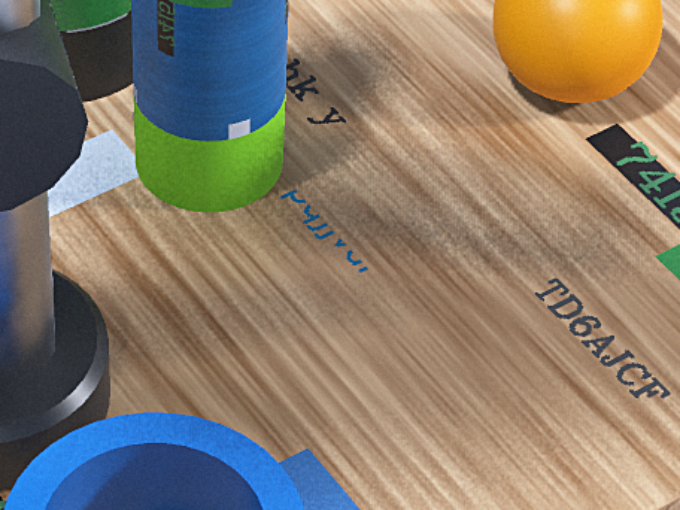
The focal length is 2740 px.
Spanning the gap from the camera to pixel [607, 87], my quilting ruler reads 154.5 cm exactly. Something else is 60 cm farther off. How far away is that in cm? 214.5 cm
